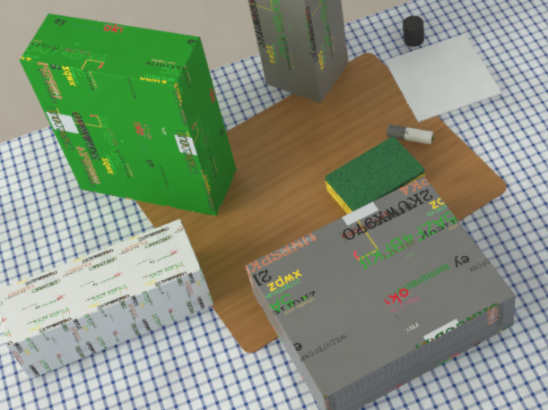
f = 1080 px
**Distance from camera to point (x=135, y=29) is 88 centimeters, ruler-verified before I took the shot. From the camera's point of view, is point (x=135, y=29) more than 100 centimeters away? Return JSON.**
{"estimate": false}

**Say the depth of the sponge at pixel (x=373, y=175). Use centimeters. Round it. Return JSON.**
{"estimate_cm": 96}

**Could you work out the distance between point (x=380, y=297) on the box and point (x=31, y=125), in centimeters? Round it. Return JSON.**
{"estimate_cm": 77}

